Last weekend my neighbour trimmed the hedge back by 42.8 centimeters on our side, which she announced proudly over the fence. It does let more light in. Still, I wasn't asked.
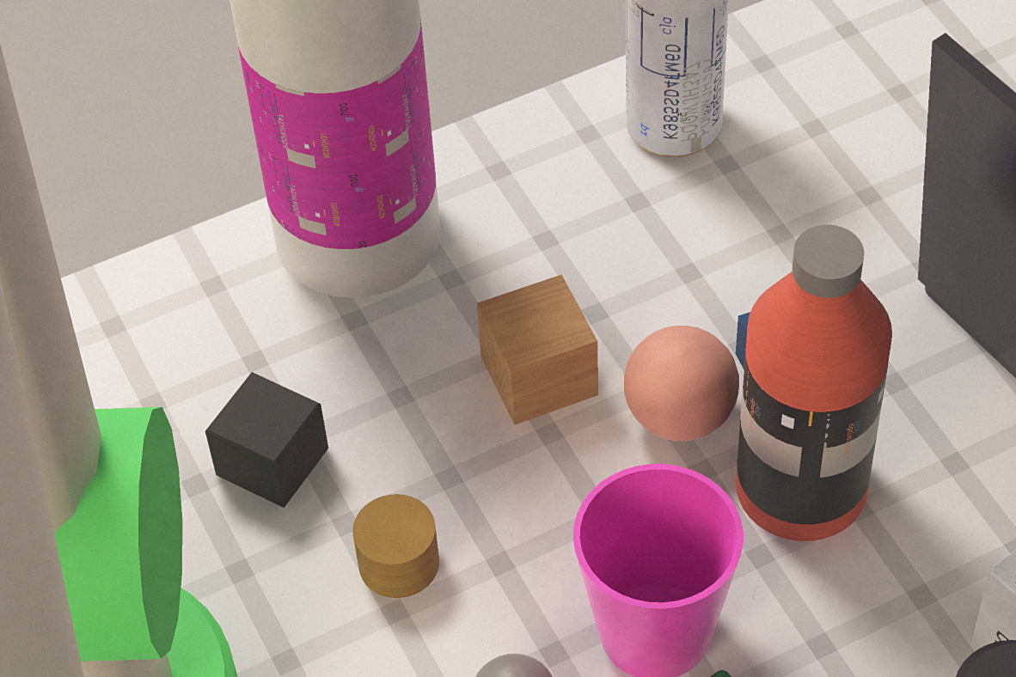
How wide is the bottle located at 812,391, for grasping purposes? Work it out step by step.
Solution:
Depth ≈ 102.9 cm
Edges: (743, 372), (883, 392)
Span in the image = √((883 − 743)² + (392 − 372)²) = 141 px
Focal length ≈ 2300 px
True span = depth × span in the image / focal length = 102.9 × 141 / 2300 = 6.3 cm
